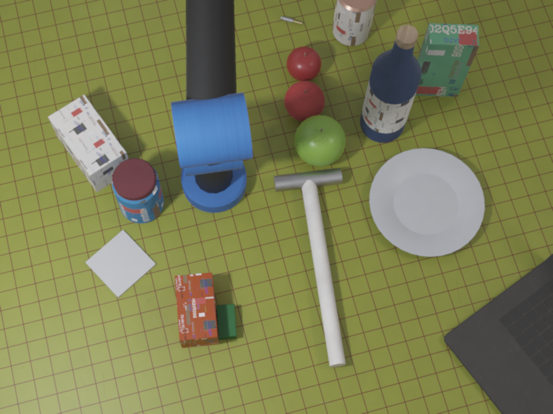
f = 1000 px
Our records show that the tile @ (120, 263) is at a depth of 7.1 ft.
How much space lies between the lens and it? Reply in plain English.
It's 7.1 ft, as stated.

